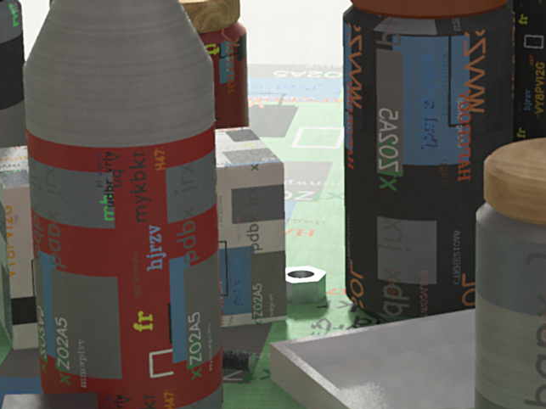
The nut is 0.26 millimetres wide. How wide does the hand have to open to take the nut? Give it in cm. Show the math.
0.26 millimetres can't be right, so I'll go by the picture.
Depth ≈ 101.8 cm
Endpoints: (286, 285), (325, 285)
Size in pixels = 325 − 286 = 39 px
Focal length ≈ 2370 px
Physical size = depth × size in pixels / focal length = 101.8 × 39 / 2370 = 1.7 cm
